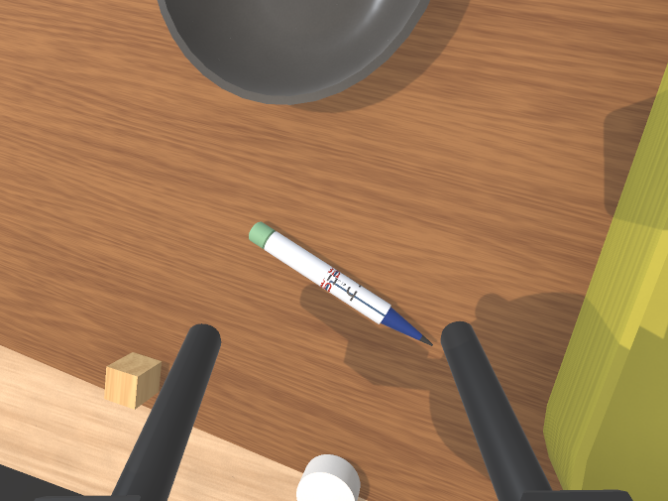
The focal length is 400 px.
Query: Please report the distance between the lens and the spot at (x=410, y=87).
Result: 0.16 m
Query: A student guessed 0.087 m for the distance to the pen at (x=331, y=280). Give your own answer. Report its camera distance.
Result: 0.169 m
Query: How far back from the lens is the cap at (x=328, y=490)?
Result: 0.18 m
